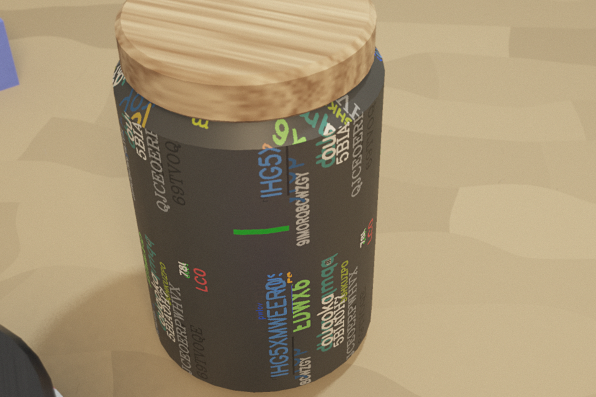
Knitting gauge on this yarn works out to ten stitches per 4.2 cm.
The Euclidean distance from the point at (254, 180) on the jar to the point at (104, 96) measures 23.4 cm.
